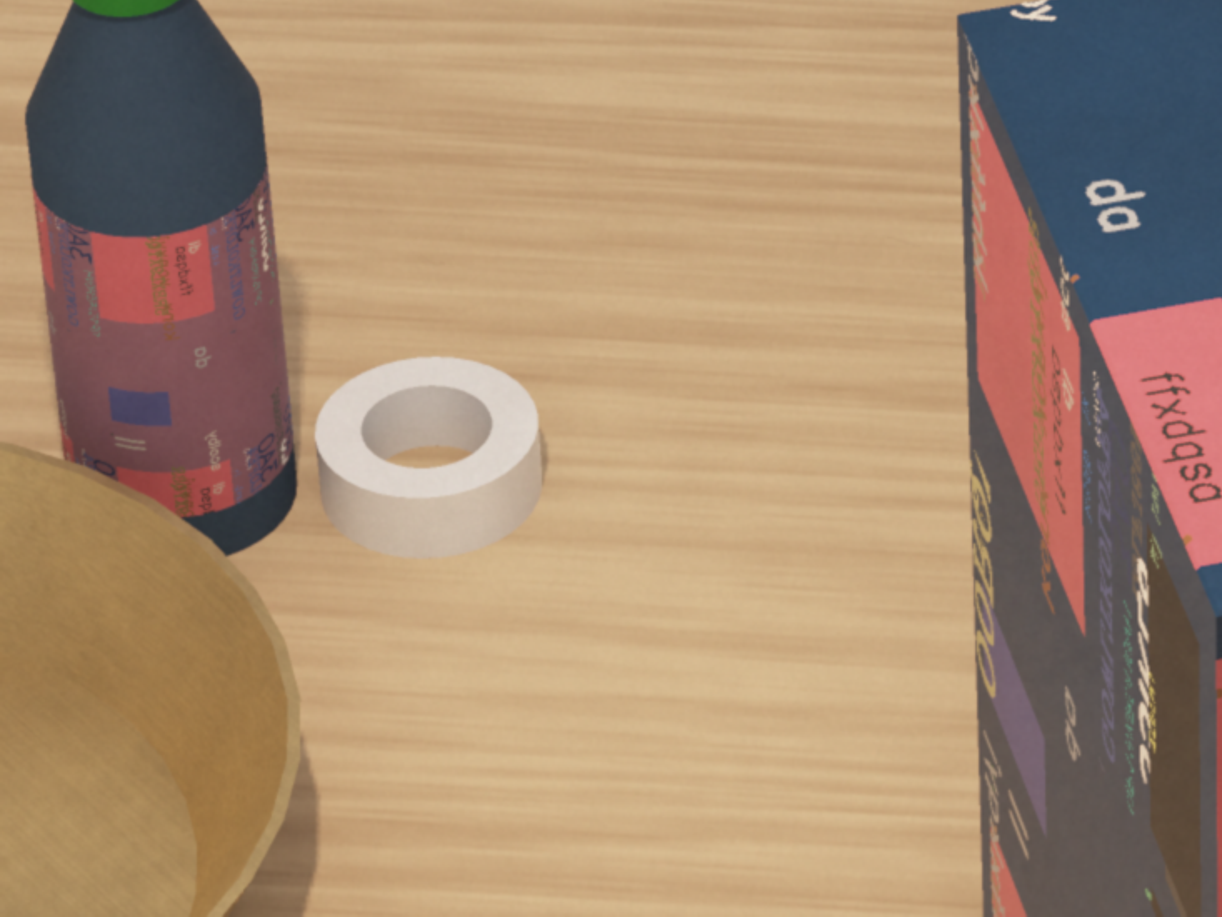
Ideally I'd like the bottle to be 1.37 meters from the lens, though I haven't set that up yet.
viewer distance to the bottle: 1.91 meters
